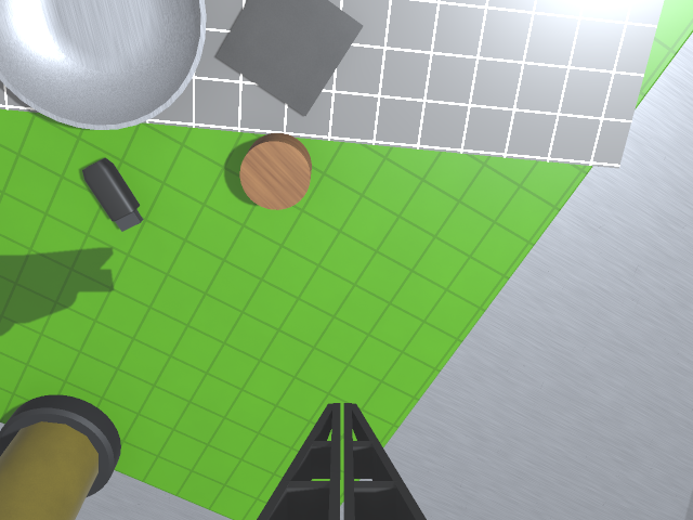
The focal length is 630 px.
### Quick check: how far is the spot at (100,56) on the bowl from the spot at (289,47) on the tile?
11.8 cm

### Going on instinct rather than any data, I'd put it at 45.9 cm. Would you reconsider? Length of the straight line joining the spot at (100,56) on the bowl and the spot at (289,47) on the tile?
11.8 cm

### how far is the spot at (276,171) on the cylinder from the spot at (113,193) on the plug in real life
11.1 cm

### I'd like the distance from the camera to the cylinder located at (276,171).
39.6 cm

